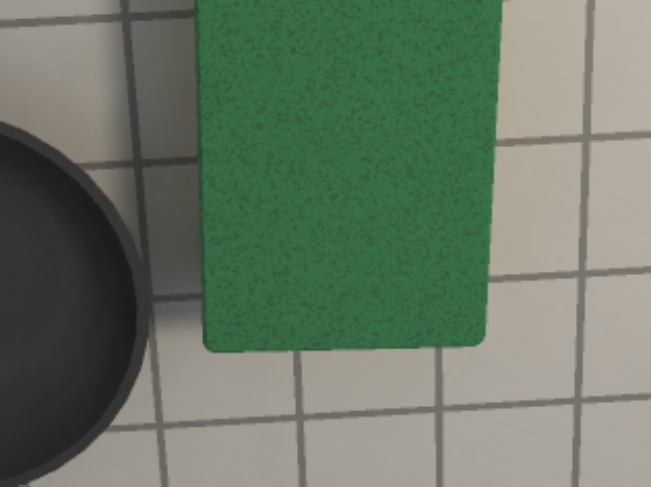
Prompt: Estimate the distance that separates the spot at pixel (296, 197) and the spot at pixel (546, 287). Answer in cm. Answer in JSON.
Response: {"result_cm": 8.4}

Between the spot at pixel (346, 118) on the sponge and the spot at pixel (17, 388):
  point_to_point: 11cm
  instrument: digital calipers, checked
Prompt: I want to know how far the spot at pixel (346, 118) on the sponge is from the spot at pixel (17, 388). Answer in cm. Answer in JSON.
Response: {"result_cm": 11}

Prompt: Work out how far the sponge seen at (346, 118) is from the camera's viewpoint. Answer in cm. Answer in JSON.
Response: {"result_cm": 27.5}

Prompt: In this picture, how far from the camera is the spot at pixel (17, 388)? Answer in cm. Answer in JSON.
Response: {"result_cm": 32.1}

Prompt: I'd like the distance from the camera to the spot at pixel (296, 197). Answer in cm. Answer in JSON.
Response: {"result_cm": 28.1}

